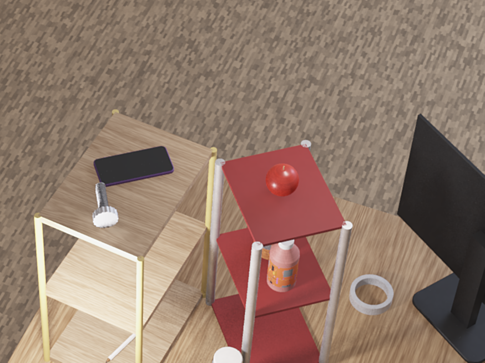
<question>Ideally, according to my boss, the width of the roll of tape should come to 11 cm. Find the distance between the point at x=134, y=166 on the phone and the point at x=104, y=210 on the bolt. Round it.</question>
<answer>Approximately 16 cm.</answer>
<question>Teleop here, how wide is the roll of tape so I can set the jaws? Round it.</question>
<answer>Around 10 cm across.</answer>
